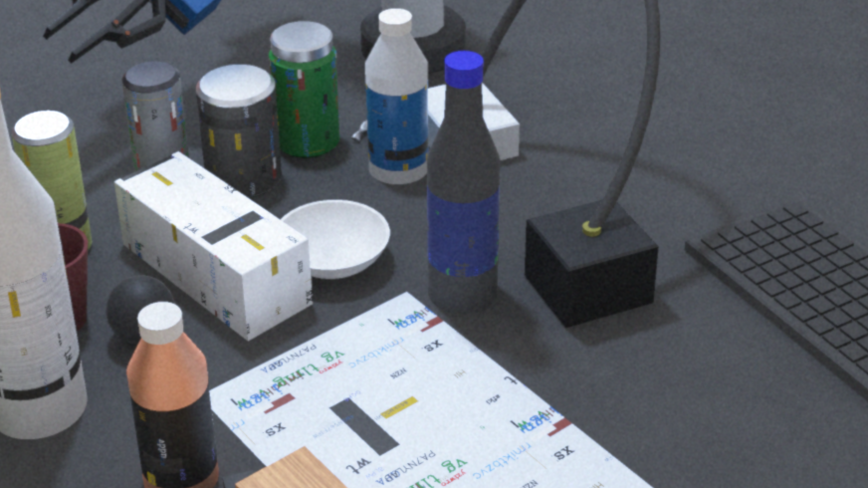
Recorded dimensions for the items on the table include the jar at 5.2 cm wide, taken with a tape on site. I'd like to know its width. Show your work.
Real span = 5.2 cm (as stated)
No estimate is needed, so the answer is 5.2 cm.
